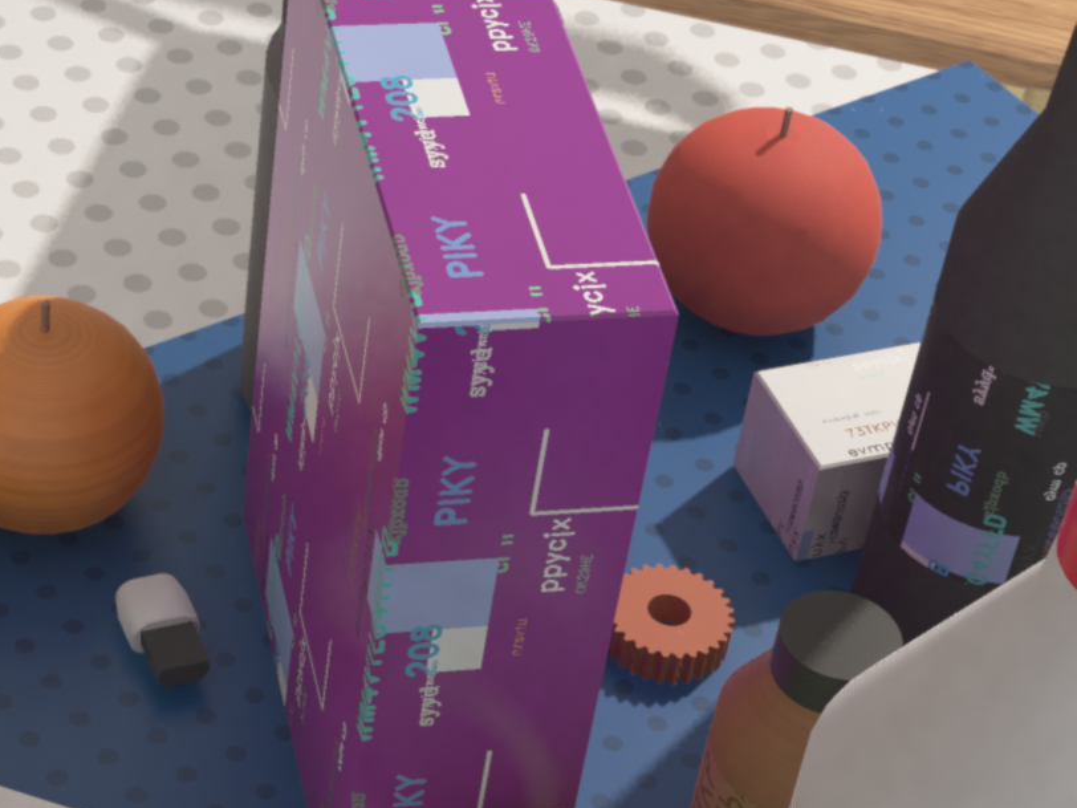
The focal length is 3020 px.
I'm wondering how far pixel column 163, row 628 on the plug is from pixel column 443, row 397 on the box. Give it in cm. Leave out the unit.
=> 21.1
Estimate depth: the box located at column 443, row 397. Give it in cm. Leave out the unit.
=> 65.7
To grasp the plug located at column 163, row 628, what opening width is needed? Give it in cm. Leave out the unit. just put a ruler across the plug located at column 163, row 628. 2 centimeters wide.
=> 2
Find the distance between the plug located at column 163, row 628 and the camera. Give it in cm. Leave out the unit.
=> 82.7
